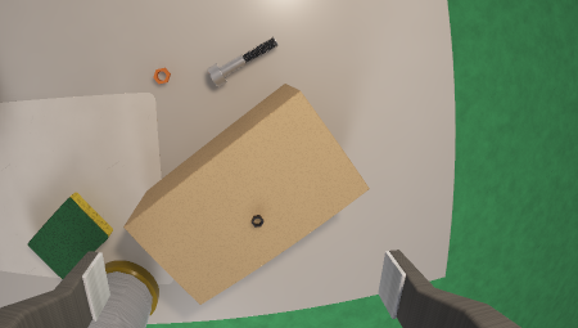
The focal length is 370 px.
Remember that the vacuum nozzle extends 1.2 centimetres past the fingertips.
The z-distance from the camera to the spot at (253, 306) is 47 centimetres.
